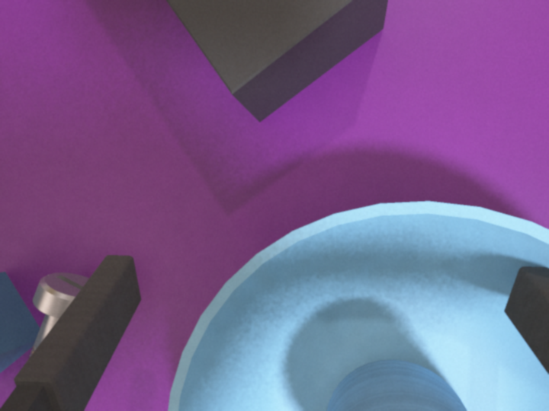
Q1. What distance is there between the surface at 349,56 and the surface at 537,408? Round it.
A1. About 0.13 m.

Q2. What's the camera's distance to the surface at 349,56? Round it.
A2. About 0.14 m.

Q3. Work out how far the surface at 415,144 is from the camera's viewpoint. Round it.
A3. About 0.13 m.

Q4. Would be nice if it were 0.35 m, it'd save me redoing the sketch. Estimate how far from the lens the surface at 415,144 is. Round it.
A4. About 0.13 m.

